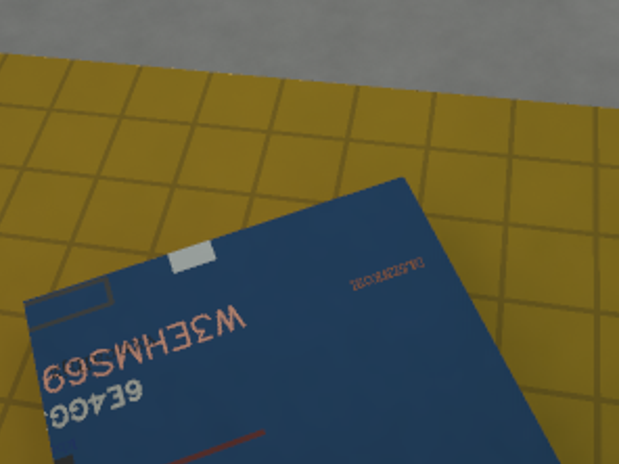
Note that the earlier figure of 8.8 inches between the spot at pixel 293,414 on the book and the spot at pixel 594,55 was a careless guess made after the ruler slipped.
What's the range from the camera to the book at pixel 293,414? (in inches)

11.2 inches

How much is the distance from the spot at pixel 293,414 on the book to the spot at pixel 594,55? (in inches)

47.2 inches

